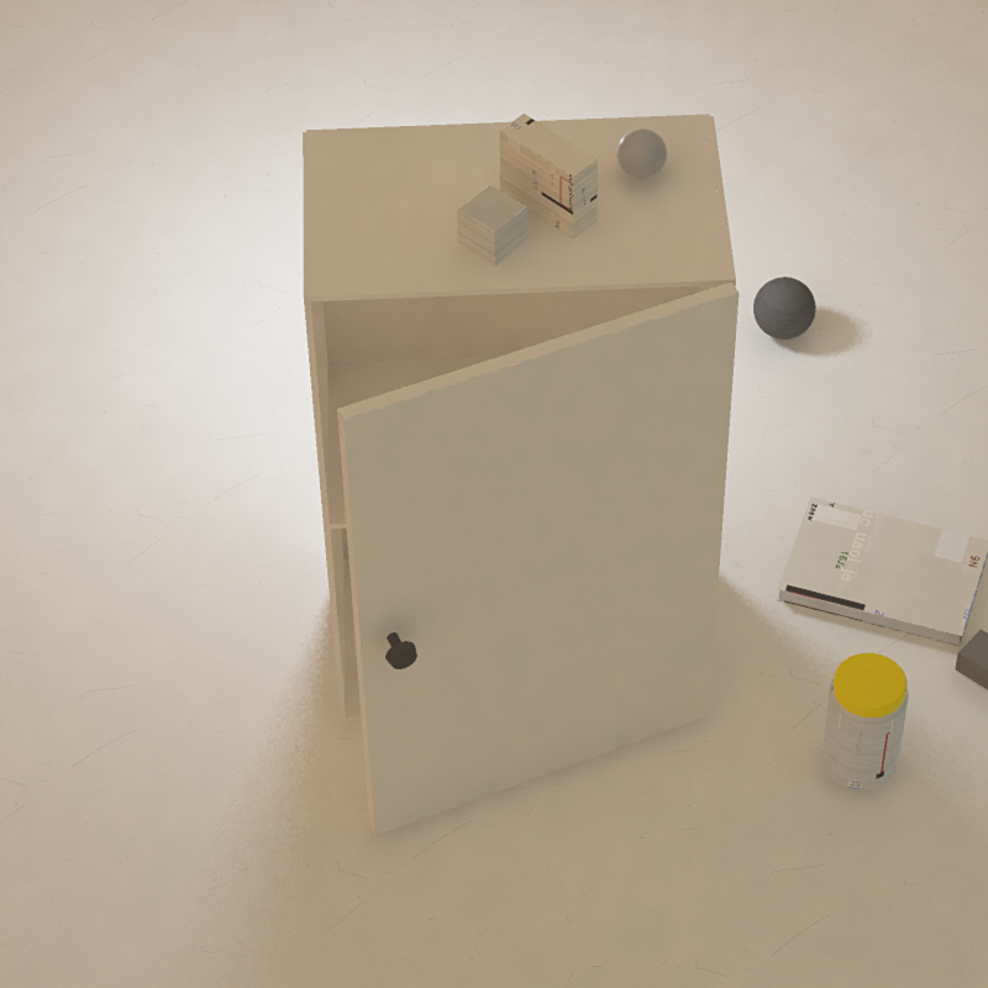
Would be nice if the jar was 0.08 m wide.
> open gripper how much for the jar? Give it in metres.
Roughly 0.07 m.
